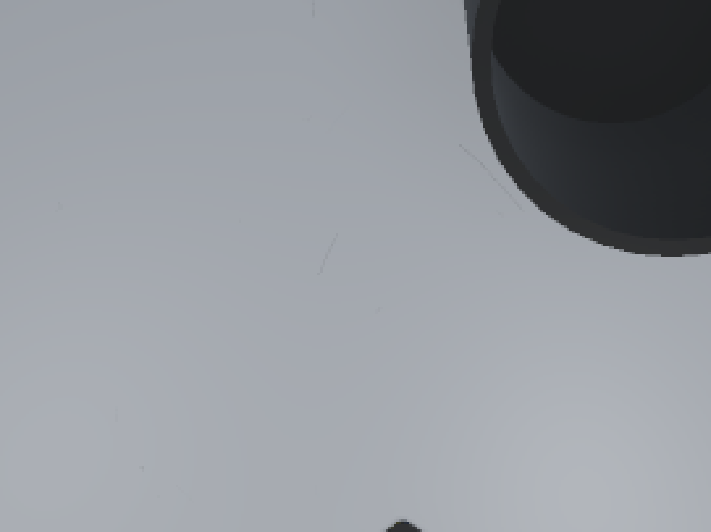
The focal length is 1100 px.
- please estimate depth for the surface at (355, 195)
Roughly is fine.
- Approximately 26 cm.
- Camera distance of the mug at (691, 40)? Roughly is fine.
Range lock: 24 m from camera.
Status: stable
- I think there's been a mix-up: it looks like 24 cm, not 24 m.
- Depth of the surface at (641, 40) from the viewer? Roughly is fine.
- It's about 24 cm away.
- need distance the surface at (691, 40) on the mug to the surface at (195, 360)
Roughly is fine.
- Close to 14 cm.
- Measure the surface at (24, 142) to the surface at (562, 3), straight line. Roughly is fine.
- About 13 cm apart.
